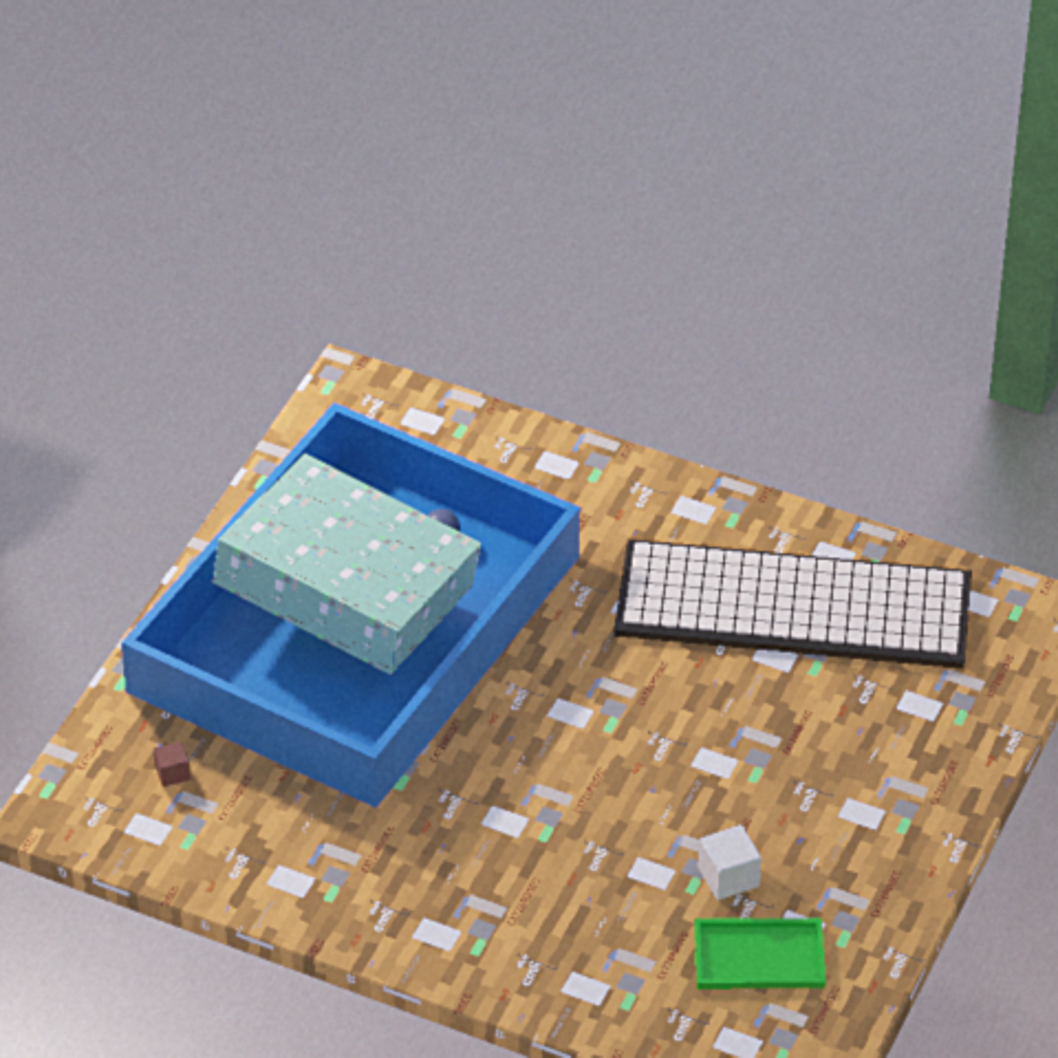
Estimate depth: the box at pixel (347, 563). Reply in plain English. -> Maybe 4.74 meters.
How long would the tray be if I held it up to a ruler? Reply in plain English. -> Estimated 0.12 meters.
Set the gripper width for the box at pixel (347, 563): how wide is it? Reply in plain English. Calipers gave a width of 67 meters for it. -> I think there's been a mix-up: it looks like 0.23 meters, not 67 meters.
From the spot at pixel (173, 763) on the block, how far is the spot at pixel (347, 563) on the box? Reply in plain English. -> Somewhere around 0.27 meters.
